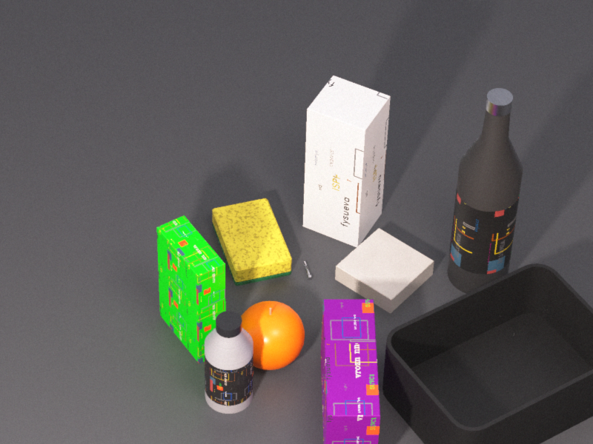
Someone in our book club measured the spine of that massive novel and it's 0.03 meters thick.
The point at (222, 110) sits 2.79 meters from the camera.
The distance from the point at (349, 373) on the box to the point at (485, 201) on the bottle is 0.28 meters.
